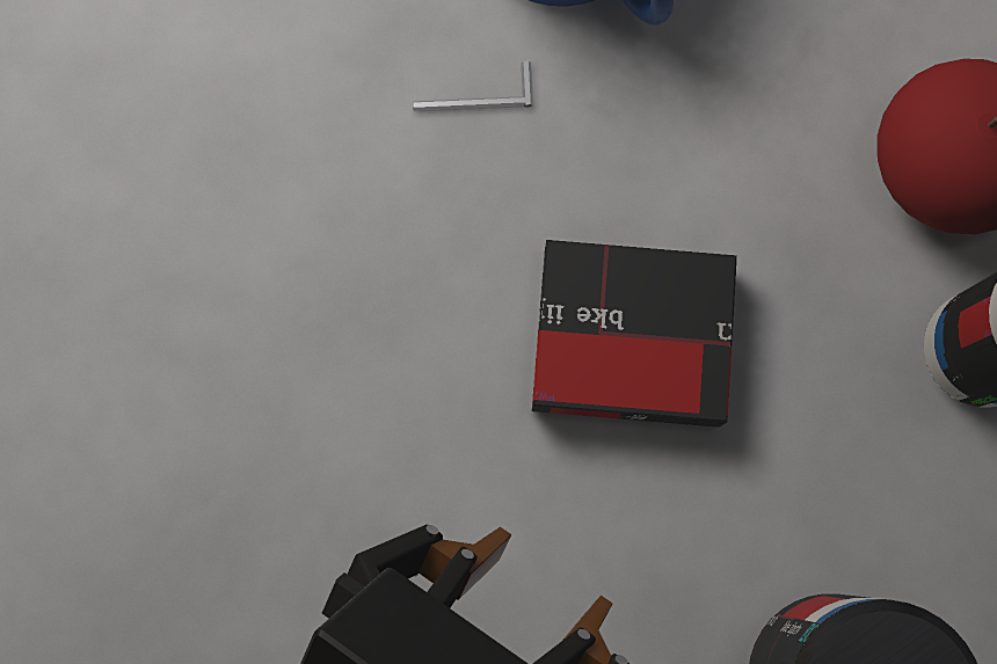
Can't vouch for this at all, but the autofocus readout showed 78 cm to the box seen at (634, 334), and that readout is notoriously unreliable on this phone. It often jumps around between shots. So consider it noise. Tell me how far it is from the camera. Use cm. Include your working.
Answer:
Real size ≈ 8.5 cm
Endpoints: (539, 325), (732, 341)
Size in the image = √((732 − 539)² + (341 − 325)²) = 194 px
Focal length ≈ 1600 px
Distance from the camera = focal length × real size / size in the image = 1600 × 8.5 / 194 = 70.1 cm
